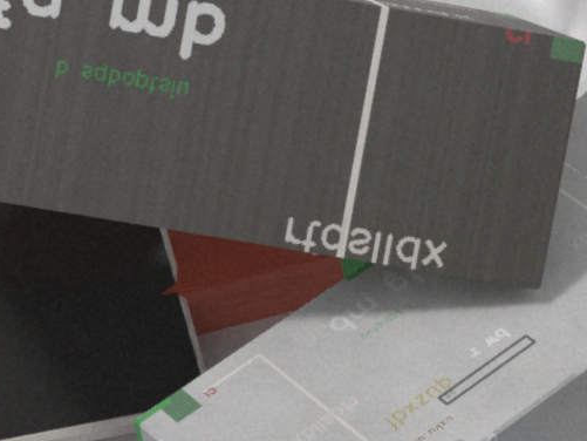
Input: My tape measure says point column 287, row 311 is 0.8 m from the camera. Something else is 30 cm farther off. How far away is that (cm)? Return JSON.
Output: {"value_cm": 110}
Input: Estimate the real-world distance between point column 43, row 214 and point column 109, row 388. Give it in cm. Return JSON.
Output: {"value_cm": 5.7}
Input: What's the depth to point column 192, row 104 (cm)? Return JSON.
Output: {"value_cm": 66.7}
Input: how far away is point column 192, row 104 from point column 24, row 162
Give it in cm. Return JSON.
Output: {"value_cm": 4.1}
